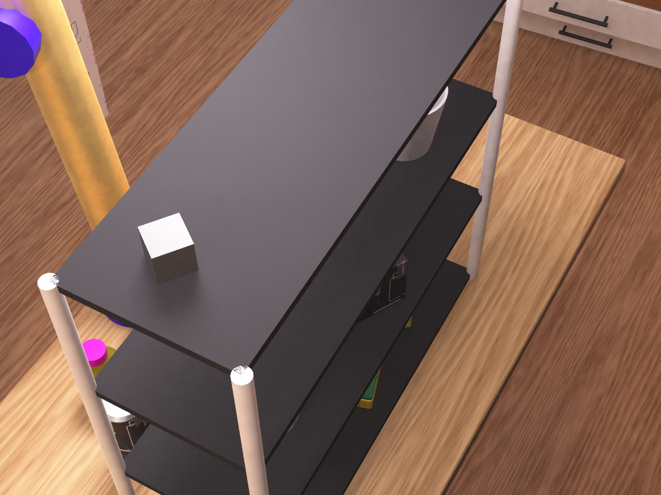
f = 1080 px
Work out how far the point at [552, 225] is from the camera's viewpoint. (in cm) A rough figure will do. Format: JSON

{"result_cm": 150}

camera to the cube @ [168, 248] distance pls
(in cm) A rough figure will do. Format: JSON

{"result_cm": 81}

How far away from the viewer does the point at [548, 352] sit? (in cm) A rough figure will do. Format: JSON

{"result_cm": 246}

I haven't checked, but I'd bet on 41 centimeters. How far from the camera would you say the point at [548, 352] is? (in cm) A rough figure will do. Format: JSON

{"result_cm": 246}

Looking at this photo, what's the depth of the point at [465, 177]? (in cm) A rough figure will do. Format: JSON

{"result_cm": 155}

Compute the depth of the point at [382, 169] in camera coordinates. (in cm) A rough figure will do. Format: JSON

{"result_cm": 90}

